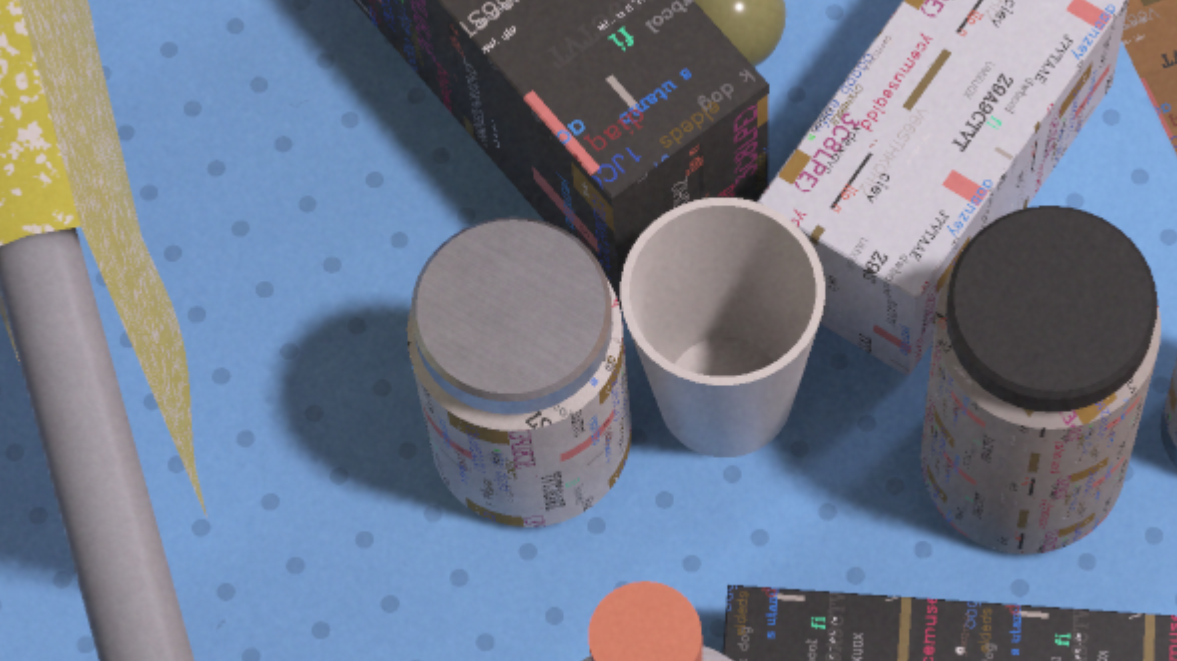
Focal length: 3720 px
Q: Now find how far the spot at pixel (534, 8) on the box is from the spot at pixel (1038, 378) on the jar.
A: approximately 23.3 cm
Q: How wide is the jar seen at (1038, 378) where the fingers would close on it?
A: approximately 6.9 cm
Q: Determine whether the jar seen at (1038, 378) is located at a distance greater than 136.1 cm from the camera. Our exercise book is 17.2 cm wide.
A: no
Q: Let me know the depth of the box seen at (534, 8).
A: approximately 126.5 cm
